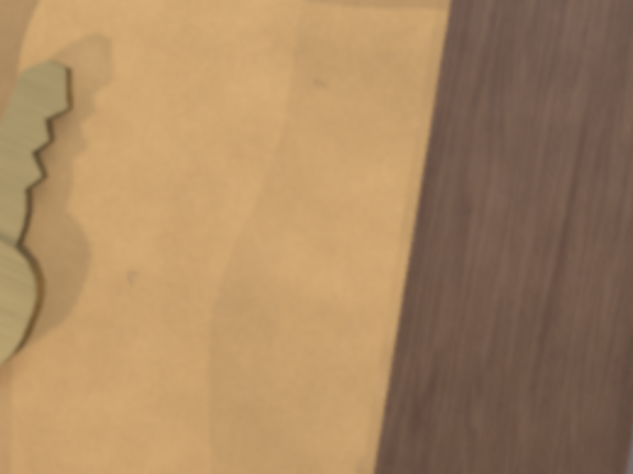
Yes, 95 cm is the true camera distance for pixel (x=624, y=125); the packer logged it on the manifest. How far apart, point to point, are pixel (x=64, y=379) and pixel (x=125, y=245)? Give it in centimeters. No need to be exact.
3 cm

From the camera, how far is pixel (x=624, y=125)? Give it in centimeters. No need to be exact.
Using the given value, 95 cm.

